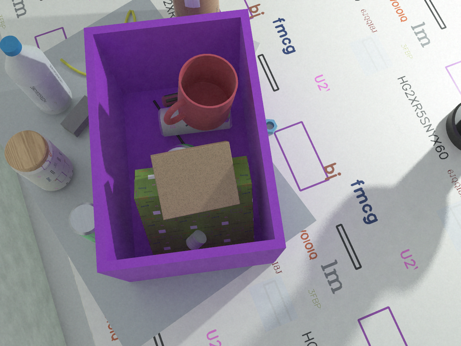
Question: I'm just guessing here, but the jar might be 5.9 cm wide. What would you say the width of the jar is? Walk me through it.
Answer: Depth ≈ 82.4 cm
Edge pixels: (26, 179), (51, 142)
Size in the image = sqrt((51 - 26)^2 + (179 - 142)^2) = 45 px
Focal length ≈ 490 px
Real size = depth * size in the image / focal length = 82.4 * 45 / 490 = 7.6 cm
